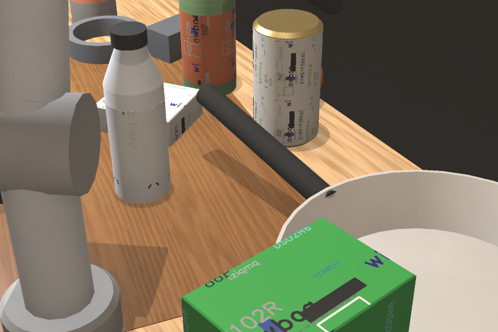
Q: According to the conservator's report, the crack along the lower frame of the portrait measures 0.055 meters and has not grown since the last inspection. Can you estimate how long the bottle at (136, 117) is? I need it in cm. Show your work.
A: Depth ~ 67.0 cm
Edge pixels: (126, 22), (146, 202)
Apparent size = sqrt((146 - 126)**2 + (202 - 22)**2) = 181 px
Focal length ~ 790 px
True size = depth * apparent size / focal length = 67.0 * 181 / 790 = 15.4 cm
